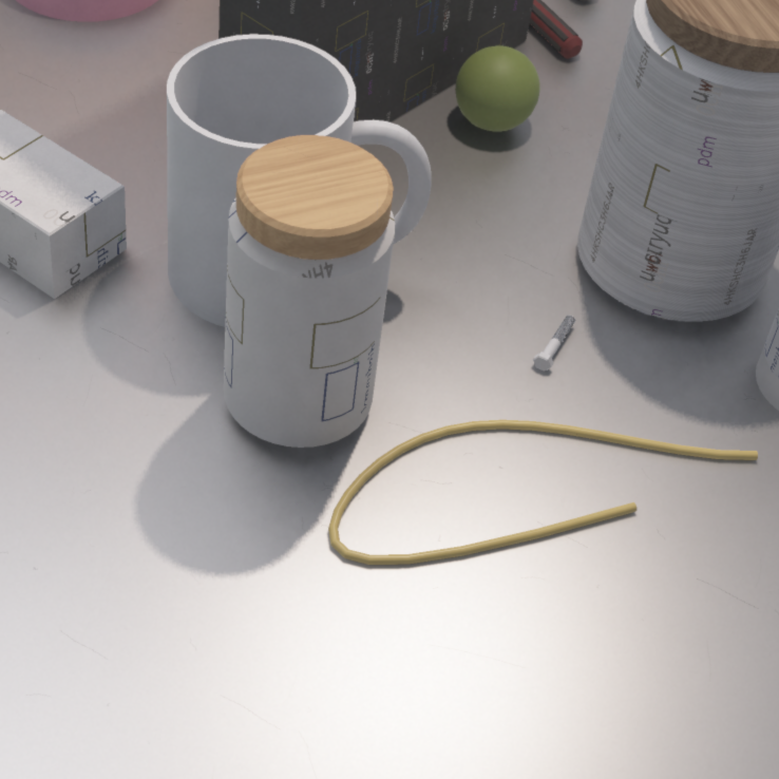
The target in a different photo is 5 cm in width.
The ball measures 4.1 cm across.
